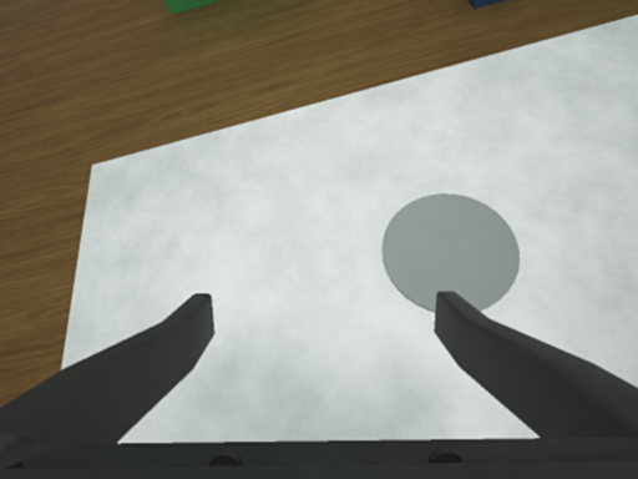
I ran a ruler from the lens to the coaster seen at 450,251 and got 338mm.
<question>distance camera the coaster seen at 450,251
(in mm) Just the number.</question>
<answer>338</answer>
